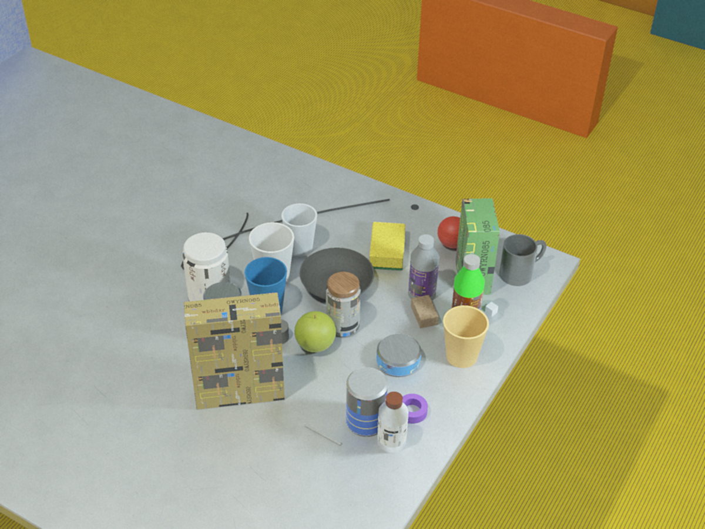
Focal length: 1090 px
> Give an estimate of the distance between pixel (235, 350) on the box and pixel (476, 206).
58 cm
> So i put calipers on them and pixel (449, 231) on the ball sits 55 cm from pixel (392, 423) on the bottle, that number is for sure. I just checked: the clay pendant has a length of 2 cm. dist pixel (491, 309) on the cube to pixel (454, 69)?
216 cm
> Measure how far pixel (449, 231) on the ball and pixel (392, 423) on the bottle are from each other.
55 cm
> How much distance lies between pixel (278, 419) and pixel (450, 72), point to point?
248 cm
